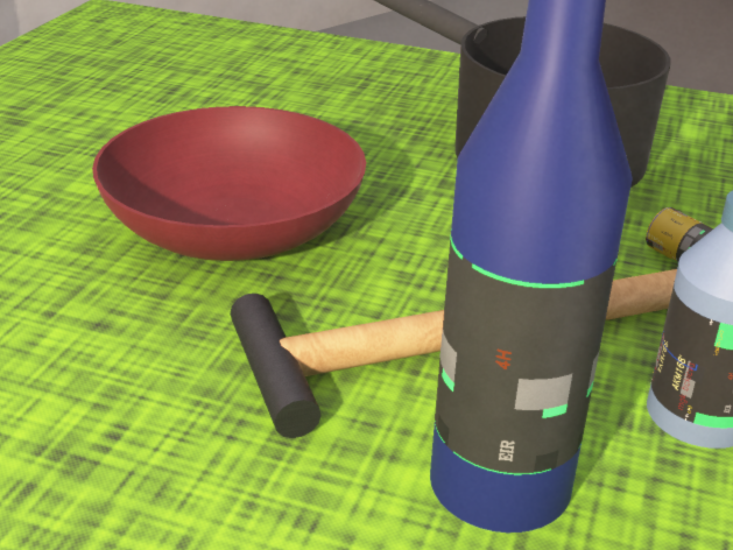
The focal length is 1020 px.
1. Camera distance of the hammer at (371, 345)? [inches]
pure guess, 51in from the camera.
~24.1in
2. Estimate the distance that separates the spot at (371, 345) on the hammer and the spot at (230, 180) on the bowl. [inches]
~10in
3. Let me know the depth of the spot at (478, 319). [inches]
~18in
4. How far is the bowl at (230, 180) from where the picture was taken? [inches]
~31.8in
